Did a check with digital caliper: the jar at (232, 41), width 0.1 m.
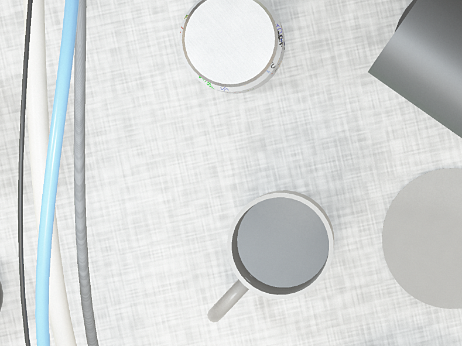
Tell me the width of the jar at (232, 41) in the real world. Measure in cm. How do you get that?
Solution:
Real size = 10.0 cm (your figure)
No estimate is needed, so the answer is 10.0 cm.
